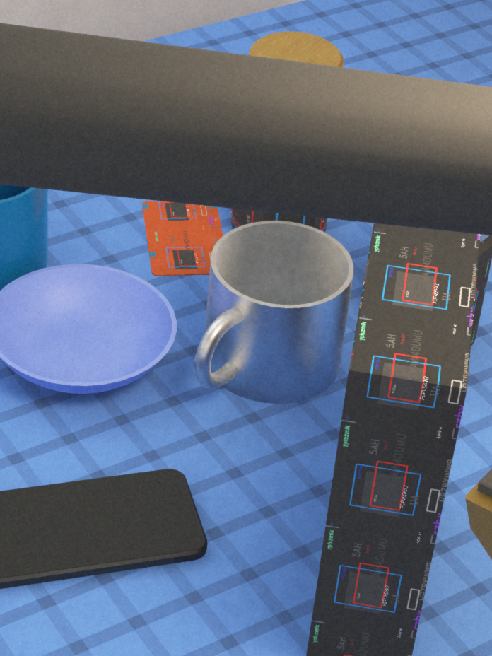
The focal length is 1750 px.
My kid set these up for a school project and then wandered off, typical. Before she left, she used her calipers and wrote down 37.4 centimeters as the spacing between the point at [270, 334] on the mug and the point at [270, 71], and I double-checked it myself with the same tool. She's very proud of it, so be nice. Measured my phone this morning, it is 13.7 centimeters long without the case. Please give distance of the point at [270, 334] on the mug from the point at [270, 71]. 37.4 centimeters
